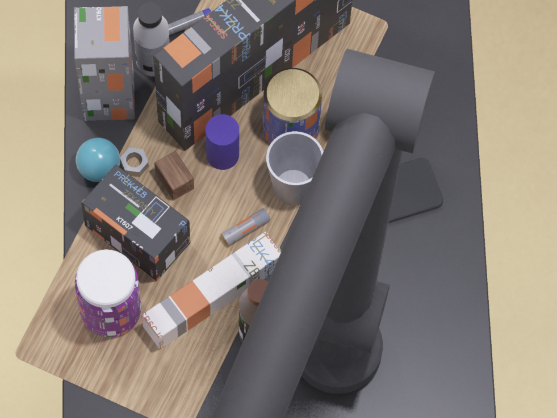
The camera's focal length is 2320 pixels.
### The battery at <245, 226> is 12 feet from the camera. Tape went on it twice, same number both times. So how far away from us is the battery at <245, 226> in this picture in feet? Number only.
12

